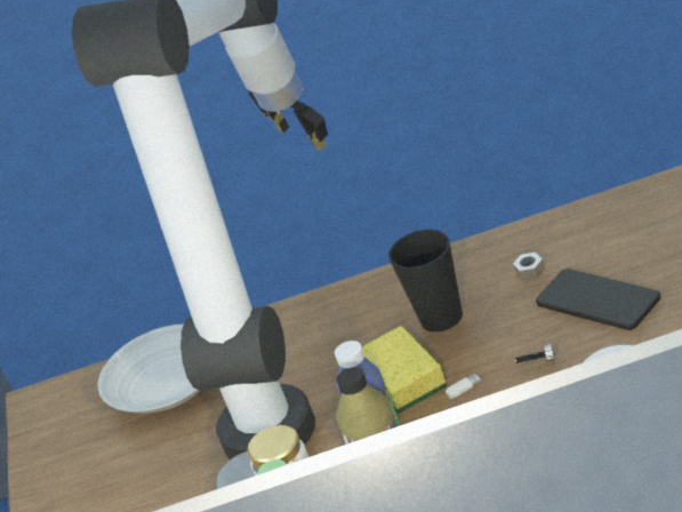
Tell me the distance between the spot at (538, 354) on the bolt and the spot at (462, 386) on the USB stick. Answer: 0.3 ft.
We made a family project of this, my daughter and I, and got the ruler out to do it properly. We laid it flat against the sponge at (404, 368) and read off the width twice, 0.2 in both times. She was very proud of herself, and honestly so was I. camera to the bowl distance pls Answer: 7.7 ft.
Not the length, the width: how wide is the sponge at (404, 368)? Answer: That 0.2 in doesn't fit this picture. I'd estimate 0.2 ft.
